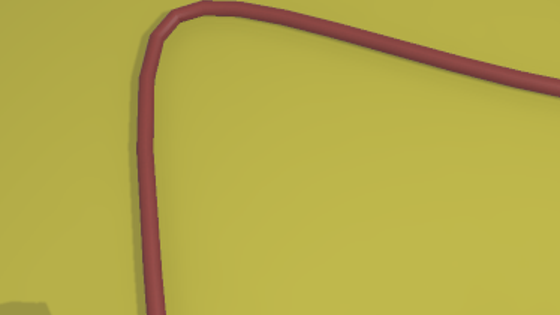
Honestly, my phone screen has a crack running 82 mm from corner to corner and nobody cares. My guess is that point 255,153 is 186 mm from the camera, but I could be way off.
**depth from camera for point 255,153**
~149 mm

